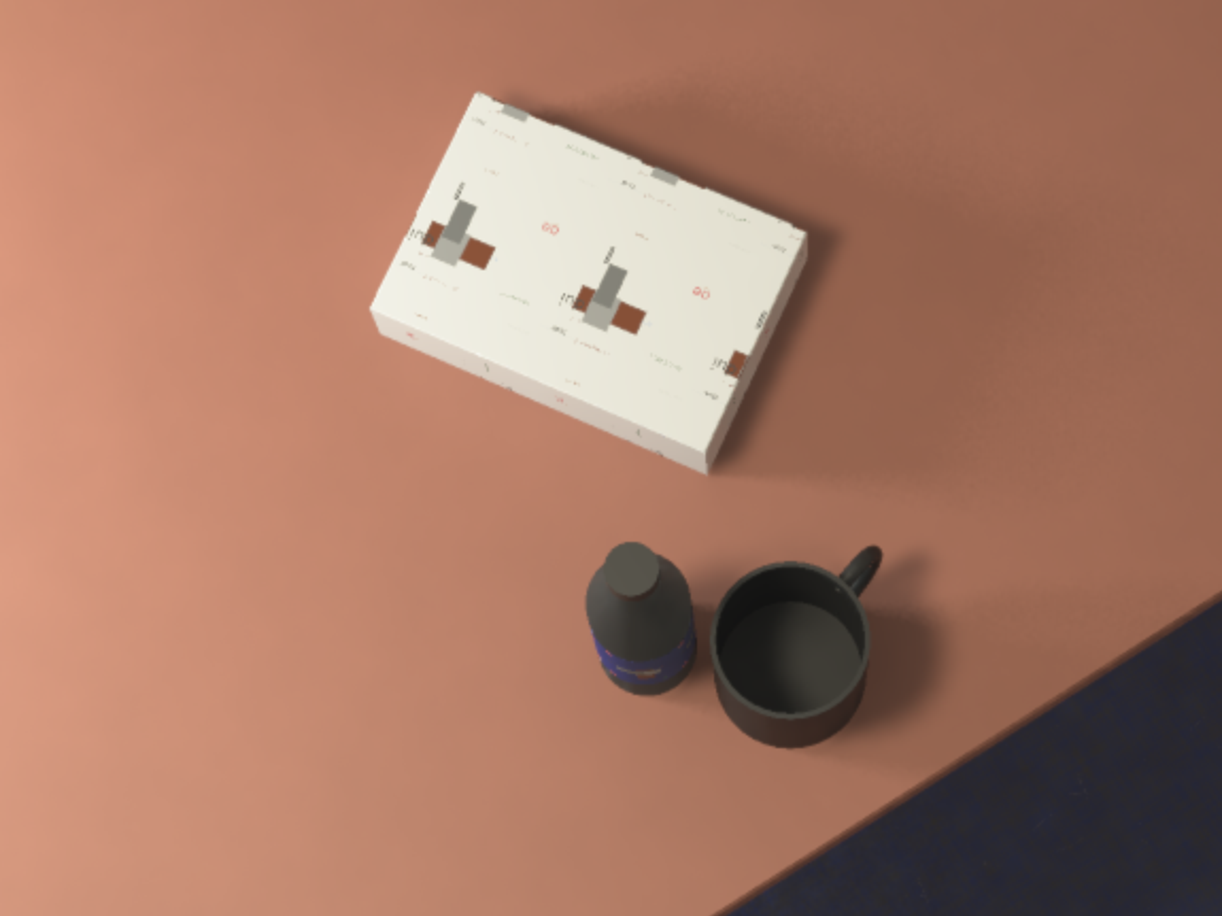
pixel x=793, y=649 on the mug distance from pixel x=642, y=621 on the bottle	0.19 metres
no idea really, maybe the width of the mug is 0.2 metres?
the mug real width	0.1 metres
